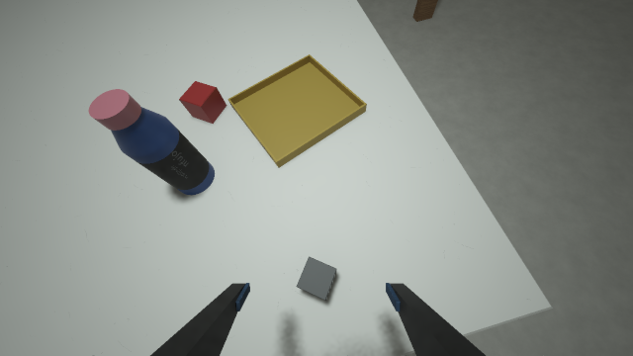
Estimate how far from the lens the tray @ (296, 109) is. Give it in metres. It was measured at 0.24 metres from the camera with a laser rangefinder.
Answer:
0.24
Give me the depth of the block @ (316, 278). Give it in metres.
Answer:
0.15
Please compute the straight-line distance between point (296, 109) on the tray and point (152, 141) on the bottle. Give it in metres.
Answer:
0.13
